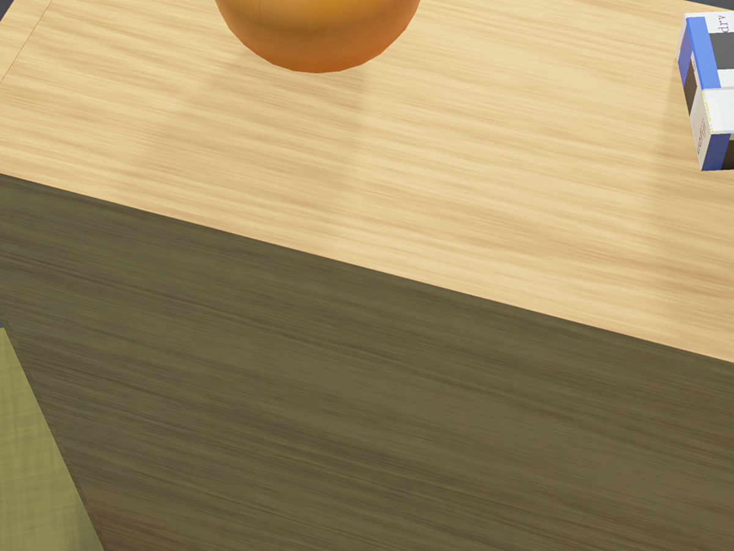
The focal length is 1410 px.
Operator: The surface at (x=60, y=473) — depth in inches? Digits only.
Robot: 37.3
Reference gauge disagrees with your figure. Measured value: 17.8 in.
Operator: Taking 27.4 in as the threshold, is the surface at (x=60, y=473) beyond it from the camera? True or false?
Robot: False.
